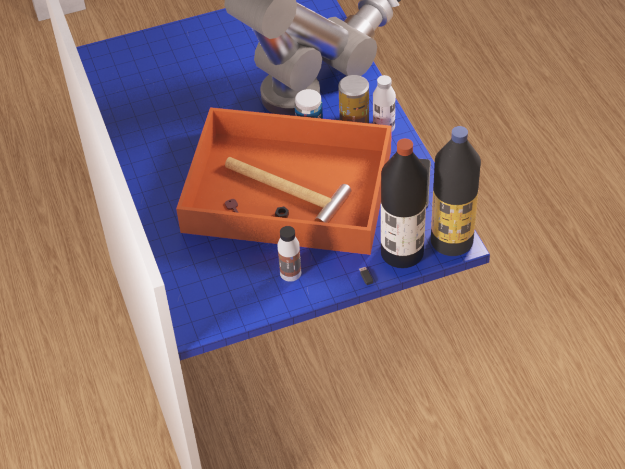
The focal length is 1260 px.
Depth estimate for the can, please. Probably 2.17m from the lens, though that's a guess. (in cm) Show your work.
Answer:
Physical size: about 6.4 cm
Edges: (339, 99), (369, 99)
Size in pixels = 369 - 339 = 30 px
Distance from the camera = focal length * physical size / size in pixels = 1260 * 6.4 / 30 = 268.8 cm
